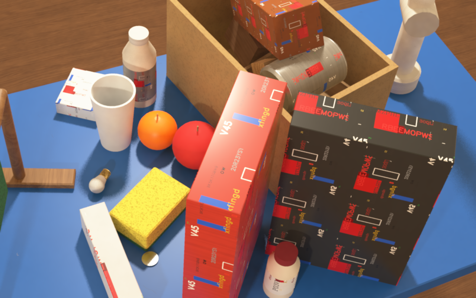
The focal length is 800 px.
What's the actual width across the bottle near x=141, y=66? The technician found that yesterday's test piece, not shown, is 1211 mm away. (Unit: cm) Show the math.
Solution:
Distance from the camera ≈ 122.8 cm
Opposite edges: (122, 67), (156, 67)
Apparent size = 156 - 122 = 34 px
Physical size = distance from the camera · apparent size / focal length = 122.8 · 34 / 800 = 5.2 cm
